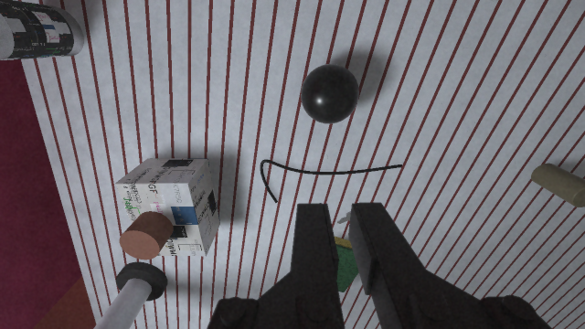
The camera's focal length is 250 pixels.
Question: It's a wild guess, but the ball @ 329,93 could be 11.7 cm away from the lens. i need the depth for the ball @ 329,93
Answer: That's 25.3 cm.

